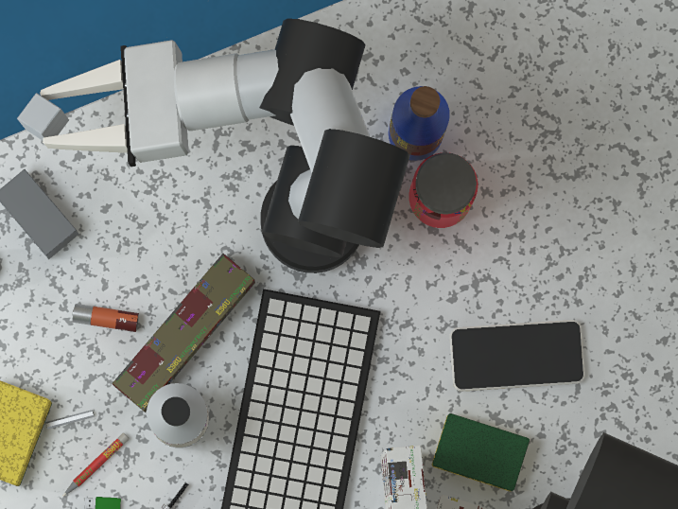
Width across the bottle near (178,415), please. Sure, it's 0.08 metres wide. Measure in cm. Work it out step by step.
Physical size = 8.0 cm, as given
So the width is 8.0 cm.
